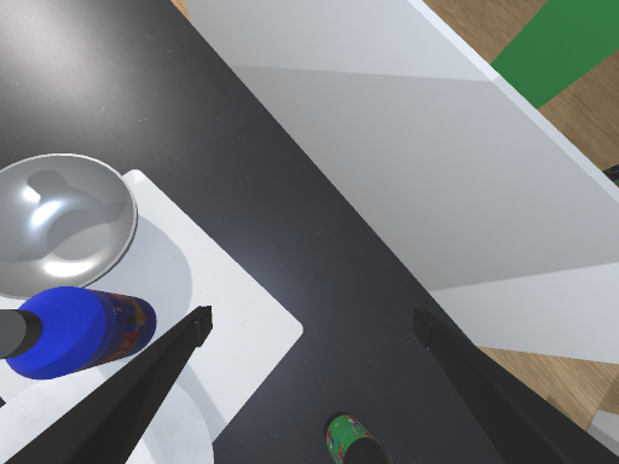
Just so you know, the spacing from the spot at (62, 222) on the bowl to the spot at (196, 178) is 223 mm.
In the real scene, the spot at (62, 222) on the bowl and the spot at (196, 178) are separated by 223 mm, point to point.
